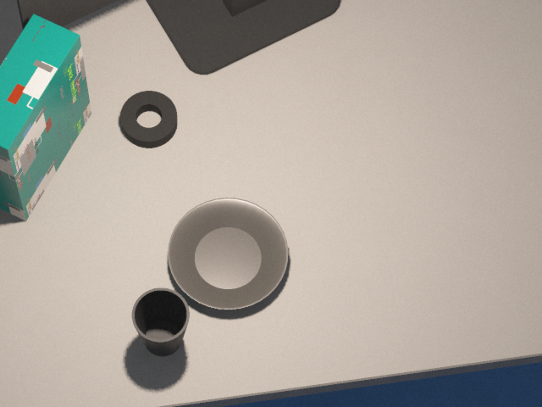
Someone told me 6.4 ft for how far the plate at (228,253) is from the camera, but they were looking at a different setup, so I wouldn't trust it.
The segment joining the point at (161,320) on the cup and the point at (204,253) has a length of 0.3 ft.
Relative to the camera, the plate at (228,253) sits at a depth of 6.8 ft.
